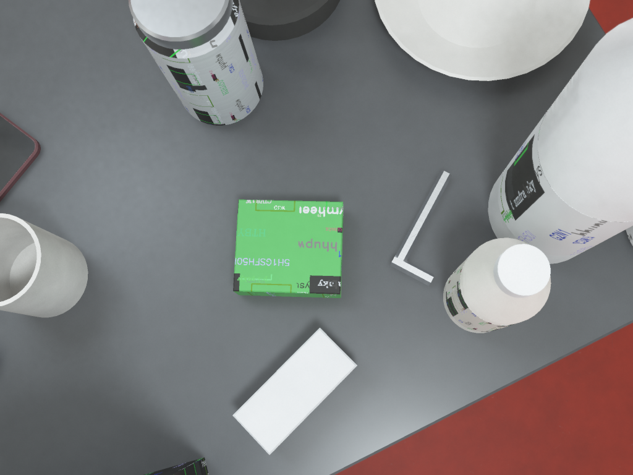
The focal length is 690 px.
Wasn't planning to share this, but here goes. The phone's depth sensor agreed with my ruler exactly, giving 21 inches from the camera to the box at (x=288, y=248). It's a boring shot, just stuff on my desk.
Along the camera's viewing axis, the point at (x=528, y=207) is 17.9 inches out.
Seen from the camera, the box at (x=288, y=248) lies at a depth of 21 inches.
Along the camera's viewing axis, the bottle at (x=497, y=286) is 16.2 inches out.
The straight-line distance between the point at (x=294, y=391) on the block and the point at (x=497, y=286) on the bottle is 7 inches.
